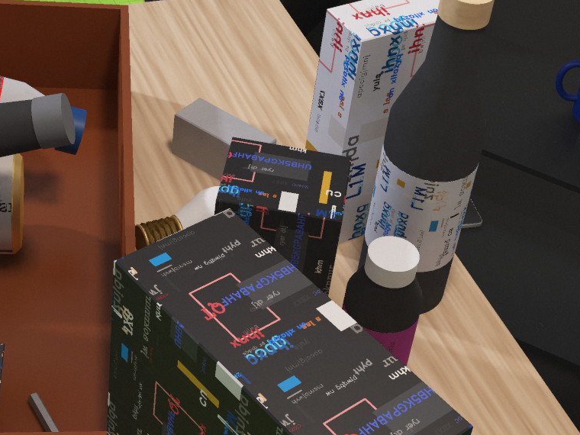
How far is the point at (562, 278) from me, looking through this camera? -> 2.121 m
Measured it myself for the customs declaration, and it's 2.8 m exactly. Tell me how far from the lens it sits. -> 2.8 m
